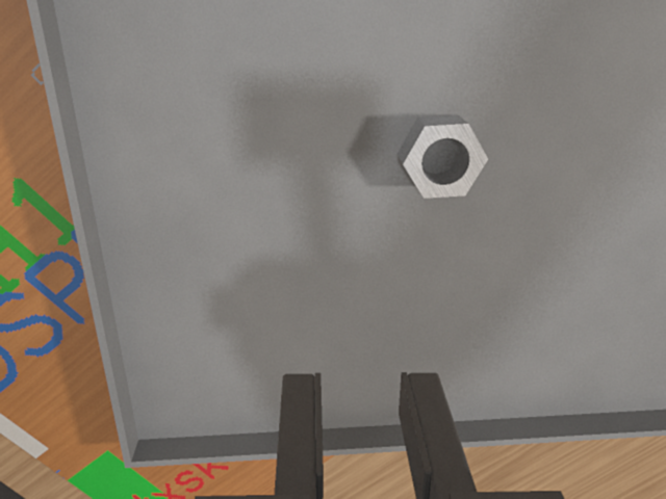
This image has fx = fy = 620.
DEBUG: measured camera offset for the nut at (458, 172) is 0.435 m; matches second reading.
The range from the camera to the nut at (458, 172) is 0.435 m.
